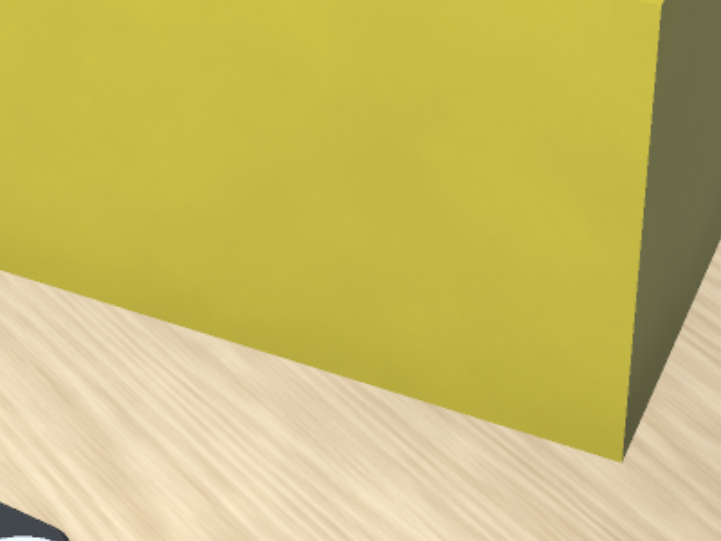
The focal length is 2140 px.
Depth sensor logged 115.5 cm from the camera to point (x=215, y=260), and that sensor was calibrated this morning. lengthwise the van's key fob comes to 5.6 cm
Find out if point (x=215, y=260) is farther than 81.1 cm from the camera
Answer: yes
